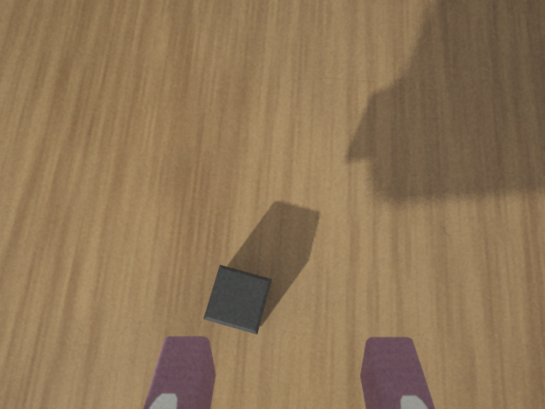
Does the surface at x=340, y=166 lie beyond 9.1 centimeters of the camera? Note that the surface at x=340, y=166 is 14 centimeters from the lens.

Yep.

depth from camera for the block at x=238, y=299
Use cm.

11.2 centimeters.

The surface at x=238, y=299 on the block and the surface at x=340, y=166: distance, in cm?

6.1 centimeters.

